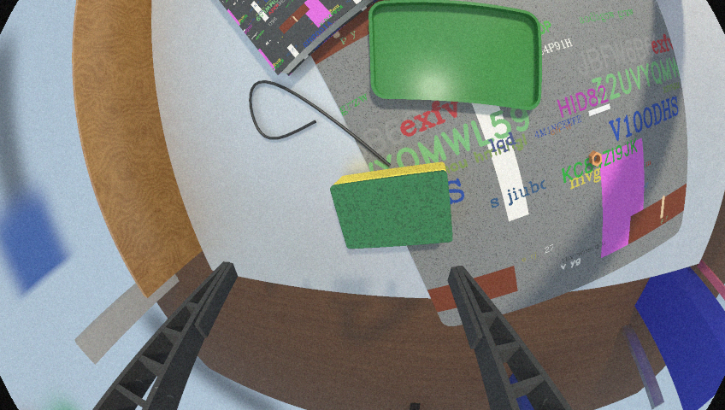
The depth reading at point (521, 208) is 20.7 centimetres.
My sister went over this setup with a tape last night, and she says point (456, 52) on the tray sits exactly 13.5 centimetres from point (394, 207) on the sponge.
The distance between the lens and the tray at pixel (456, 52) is 16 centimetres.
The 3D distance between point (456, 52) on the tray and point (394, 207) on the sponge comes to 13.5 centimetres.
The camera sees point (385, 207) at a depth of 20 centimetres.
